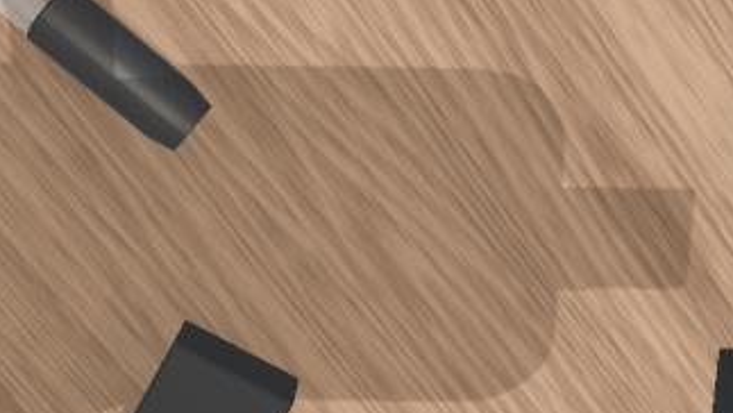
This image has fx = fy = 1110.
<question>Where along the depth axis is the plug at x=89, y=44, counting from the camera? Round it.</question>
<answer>Approx. 22 cm</answer>
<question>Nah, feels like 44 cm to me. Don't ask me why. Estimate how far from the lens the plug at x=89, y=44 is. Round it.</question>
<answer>Approx. 22 cm</answer>
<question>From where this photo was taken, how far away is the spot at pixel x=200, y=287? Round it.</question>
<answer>Approx. 24 cm</answer>
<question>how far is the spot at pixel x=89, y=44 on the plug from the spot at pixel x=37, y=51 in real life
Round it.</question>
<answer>Approx. 2 cm</answer>
